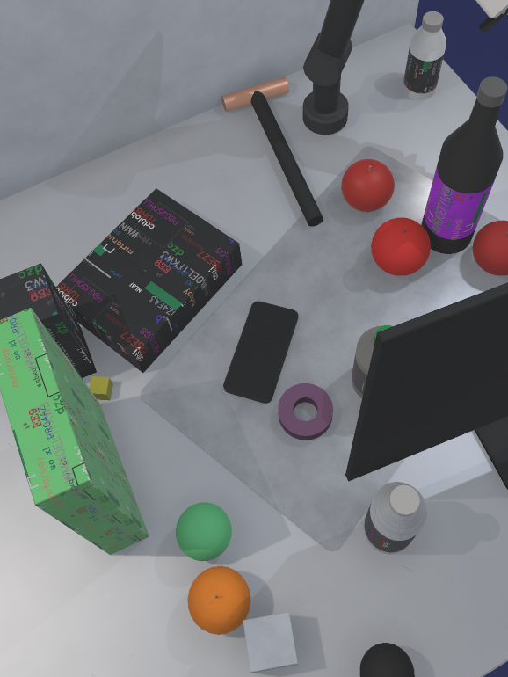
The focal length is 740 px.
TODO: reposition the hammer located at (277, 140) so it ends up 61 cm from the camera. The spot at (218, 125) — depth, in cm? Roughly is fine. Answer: 119
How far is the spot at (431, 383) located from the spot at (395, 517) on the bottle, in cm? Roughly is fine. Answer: 23
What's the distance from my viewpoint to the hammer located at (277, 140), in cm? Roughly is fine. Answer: 114
